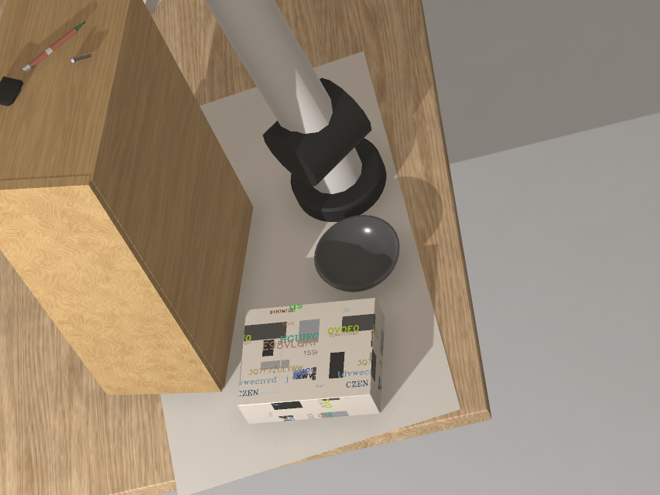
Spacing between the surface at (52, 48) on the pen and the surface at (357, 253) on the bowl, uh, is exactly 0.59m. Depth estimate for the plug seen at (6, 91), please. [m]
Approximately 2.67m.
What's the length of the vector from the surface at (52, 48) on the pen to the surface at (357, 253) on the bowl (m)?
0.59m.
